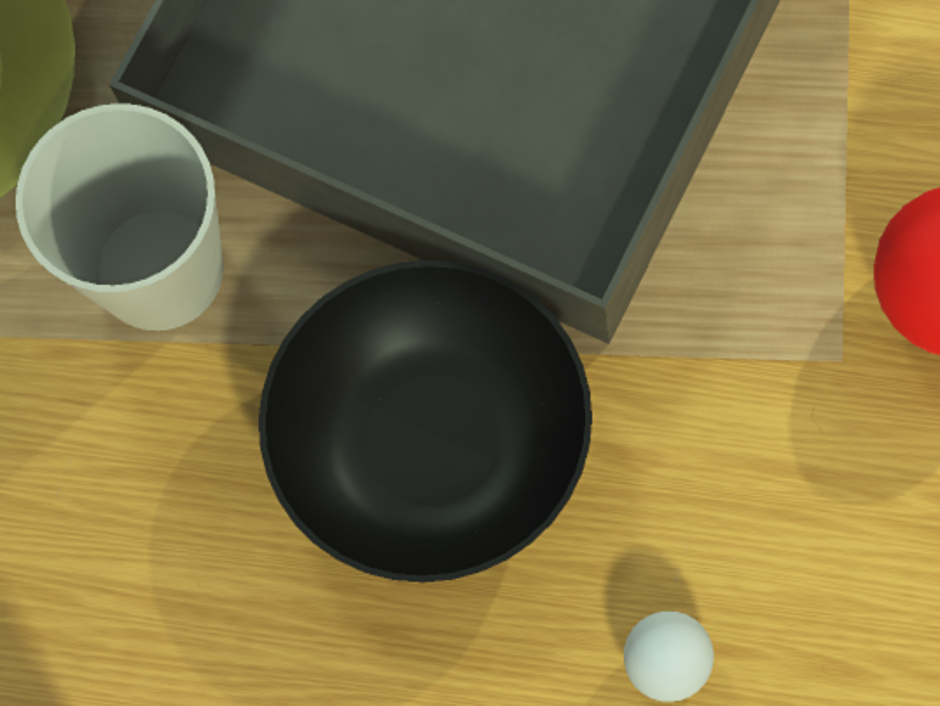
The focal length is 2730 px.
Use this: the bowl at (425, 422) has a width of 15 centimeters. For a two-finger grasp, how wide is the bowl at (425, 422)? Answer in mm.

150

